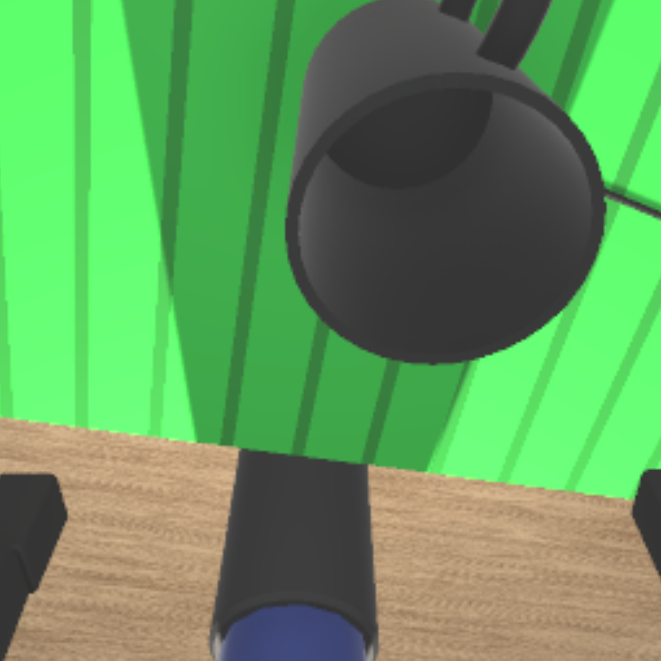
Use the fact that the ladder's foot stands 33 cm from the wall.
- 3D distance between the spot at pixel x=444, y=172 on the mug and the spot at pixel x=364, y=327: 11 cm
